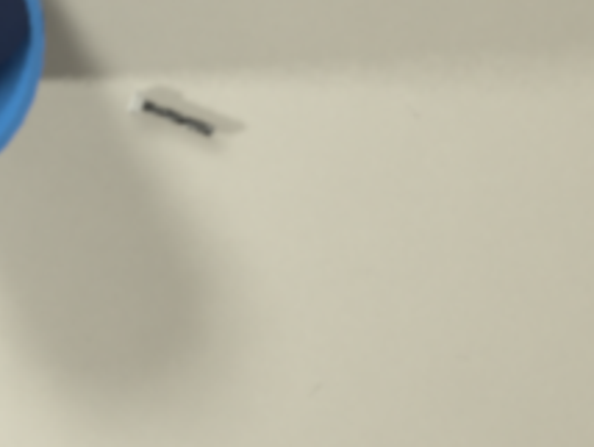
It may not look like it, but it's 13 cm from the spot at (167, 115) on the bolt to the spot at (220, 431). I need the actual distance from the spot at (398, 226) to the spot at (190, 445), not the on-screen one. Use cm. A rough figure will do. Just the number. 12
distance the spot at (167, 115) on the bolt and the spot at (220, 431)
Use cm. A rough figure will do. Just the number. 13
